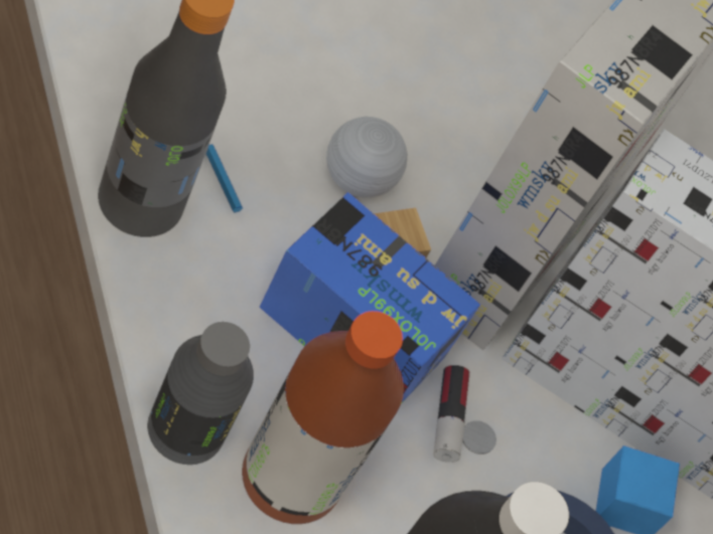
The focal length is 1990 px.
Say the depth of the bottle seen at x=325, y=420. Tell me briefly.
Close to 1.147 meters.
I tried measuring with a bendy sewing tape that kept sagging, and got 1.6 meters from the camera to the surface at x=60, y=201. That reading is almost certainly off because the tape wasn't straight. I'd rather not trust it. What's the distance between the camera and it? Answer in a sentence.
The depth is 2.252 meters.
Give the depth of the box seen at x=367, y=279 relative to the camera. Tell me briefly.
1.279 meters or so.
